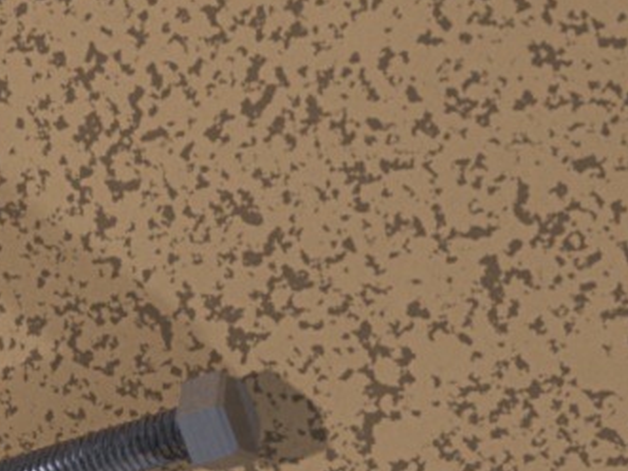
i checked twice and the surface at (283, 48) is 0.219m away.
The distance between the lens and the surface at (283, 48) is 0.219m.
